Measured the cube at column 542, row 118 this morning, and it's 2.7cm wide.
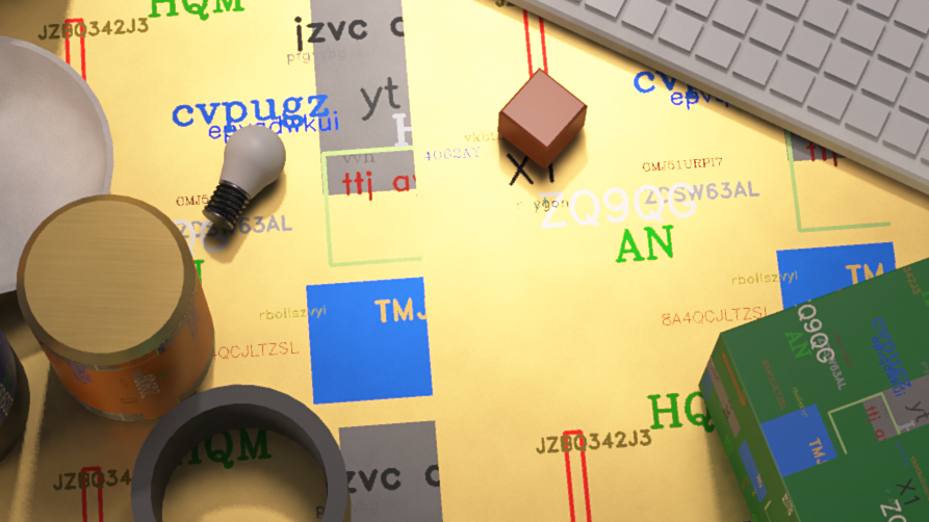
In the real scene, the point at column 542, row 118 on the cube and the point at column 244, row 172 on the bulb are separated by 11.3cm, point to point.
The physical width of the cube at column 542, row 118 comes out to 2.7cm.
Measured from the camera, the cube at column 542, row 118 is 93.8cm away.
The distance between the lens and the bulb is 93.6cm.
